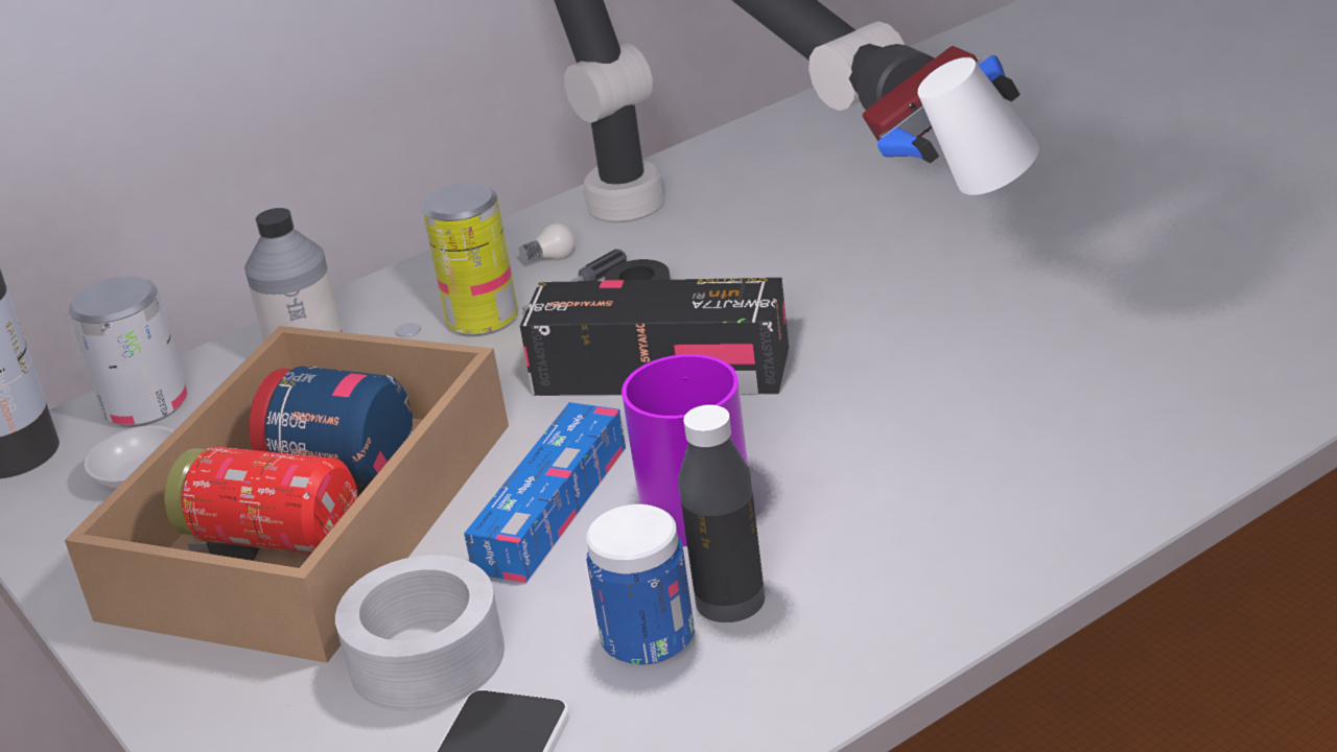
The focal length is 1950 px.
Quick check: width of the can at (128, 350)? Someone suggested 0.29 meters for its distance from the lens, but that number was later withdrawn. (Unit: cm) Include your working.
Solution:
Depth ≈ 163.4 cm
Opposite edges: (85, 365), (172, 337)
Size in the image = √((172 − 85)² + (365 − 337)²) = 91 px
Real size = depth × size in the image ÷ focal length = 163.4 × 91 ÷ 1950 = 7.6 cm
